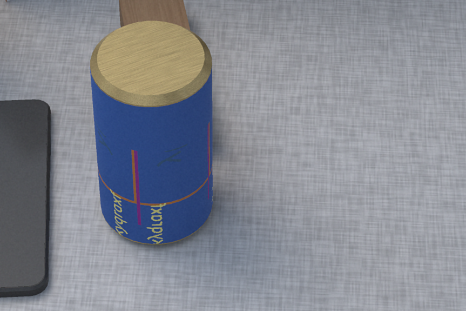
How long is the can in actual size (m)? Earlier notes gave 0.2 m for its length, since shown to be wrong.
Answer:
0.133
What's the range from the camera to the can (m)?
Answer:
0.885
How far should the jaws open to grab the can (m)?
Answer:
0.064
